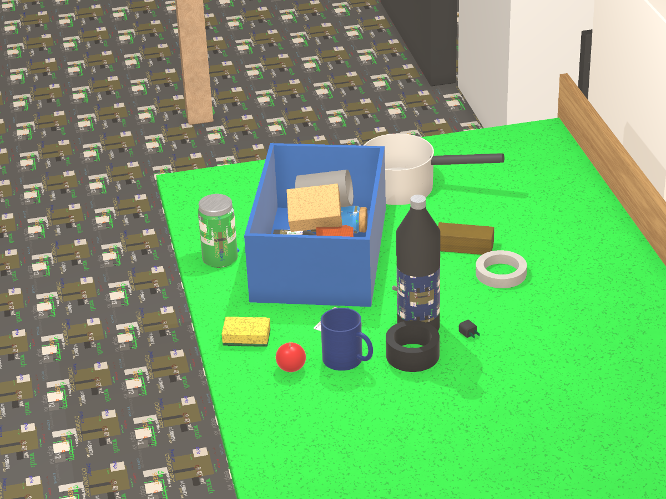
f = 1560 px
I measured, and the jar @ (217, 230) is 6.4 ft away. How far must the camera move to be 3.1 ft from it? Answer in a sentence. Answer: It works out to 3.3 ft.
